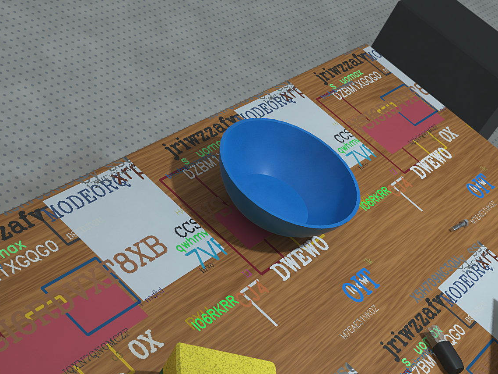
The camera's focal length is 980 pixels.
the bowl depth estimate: 0.819 meters
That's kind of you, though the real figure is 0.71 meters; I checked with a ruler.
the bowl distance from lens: 0.71 meters
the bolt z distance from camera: 0.757 meters
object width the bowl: 0.101 meters
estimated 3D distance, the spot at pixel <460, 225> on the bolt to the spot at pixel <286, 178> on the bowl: 0.149 meters
